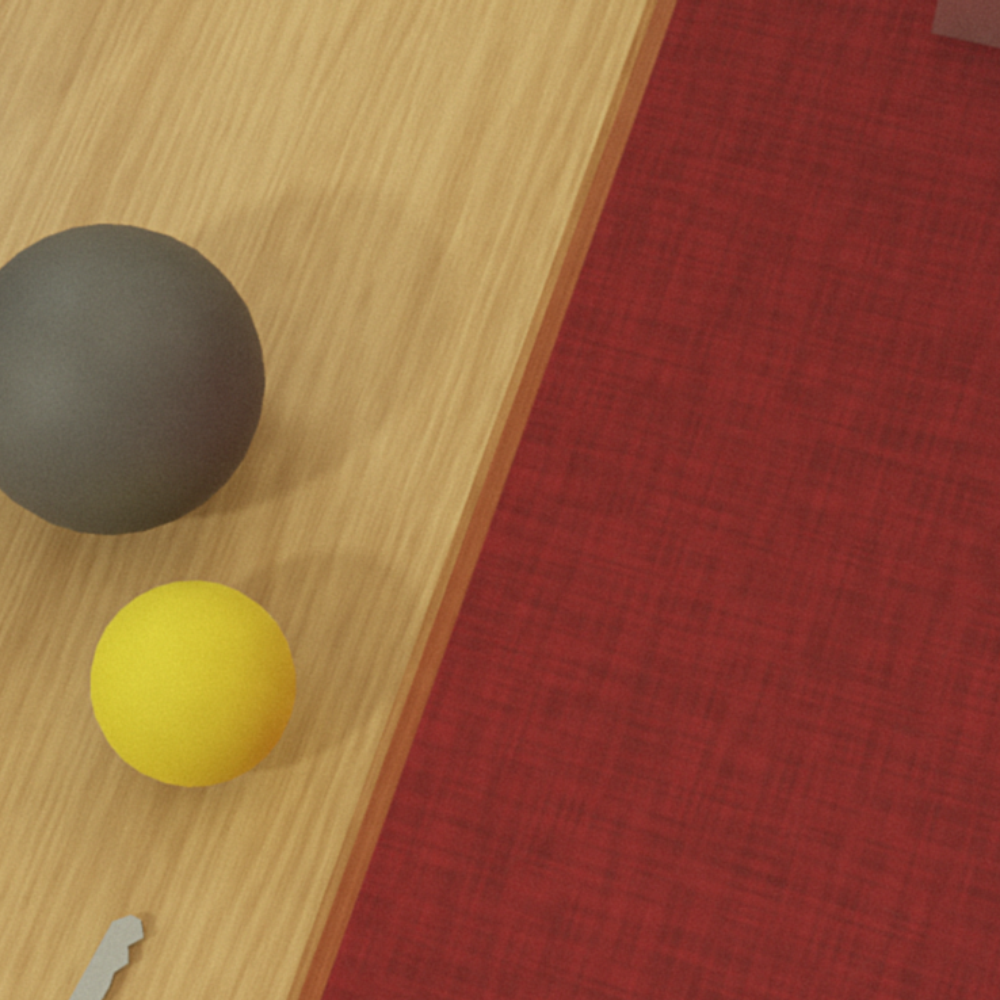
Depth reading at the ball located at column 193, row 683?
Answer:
approx. 50.9 centimetres
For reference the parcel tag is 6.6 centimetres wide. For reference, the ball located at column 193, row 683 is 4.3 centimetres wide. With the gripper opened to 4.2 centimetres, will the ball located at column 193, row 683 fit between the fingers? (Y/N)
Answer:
N
